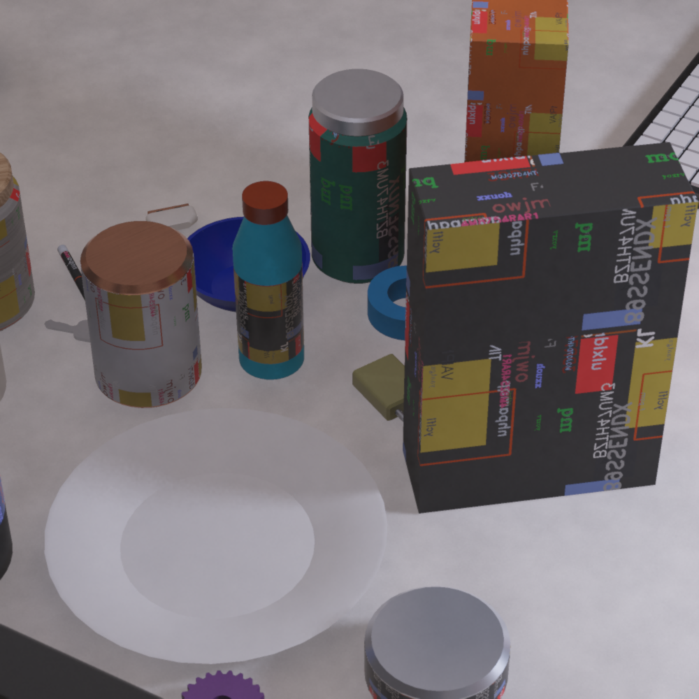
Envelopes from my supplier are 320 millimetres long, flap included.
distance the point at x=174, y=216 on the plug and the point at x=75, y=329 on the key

Approx. 135 millimetres.

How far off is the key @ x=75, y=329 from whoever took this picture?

Approx. 1363 millimetres.

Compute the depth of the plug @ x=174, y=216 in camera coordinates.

Approx. 1448 millimetres.

